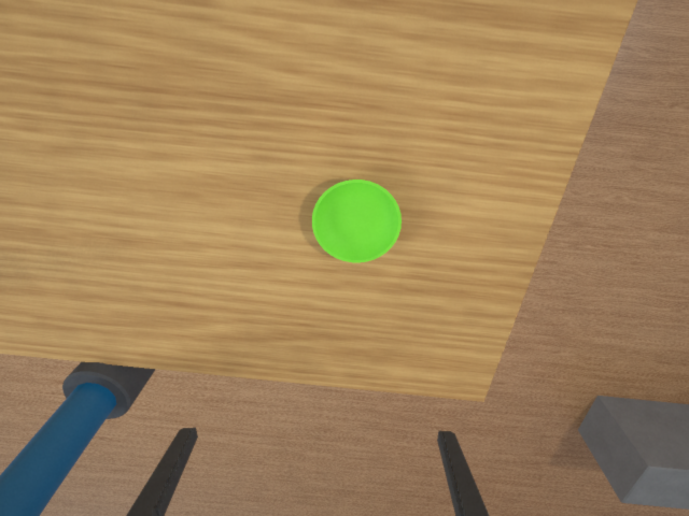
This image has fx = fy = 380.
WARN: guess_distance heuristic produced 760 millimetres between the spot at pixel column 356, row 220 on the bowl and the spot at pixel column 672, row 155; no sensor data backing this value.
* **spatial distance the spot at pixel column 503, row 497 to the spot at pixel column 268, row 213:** 1790 millimetres
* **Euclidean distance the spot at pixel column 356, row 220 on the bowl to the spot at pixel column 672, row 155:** 1000 millimetres
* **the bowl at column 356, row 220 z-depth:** 393 millimetres
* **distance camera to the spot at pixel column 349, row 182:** 361 millimetres
